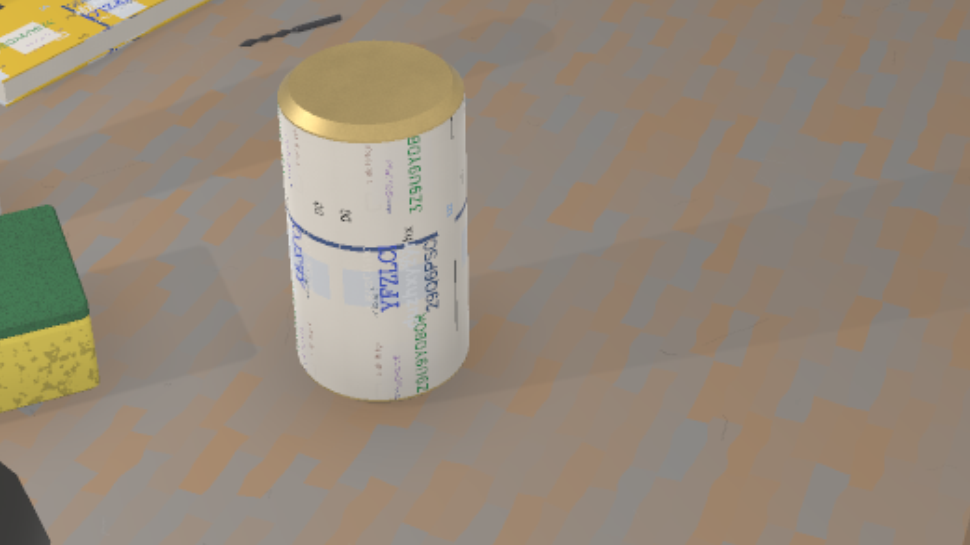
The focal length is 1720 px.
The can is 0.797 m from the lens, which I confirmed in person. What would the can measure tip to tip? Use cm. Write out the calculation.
Distance = 79.7 cm (from the question)
Edges: (370, 41), (377, 402)
Size in the image = √((377 - 370)² + (402 - 41)²) = 361 px
Physical size = distance × size in the image / focal length = 79.7 × 361 / 1720 = 16.7 cm
